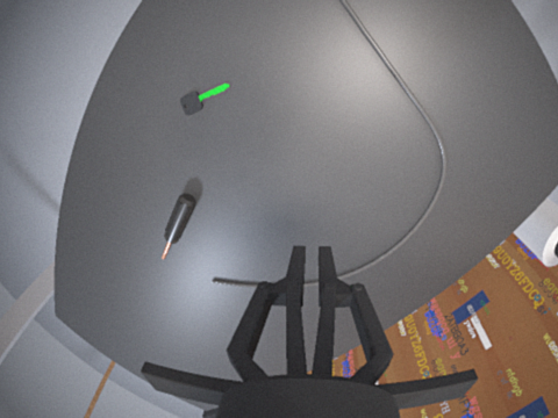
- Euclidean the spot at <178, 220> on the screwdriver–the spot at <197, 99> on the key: 12.9 centimetres
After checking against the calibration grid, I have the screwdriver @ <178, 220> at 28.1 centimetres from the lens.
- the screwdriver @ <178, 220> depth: 28.1 centimetres
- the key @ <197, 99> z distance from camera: 23.6 centimetres
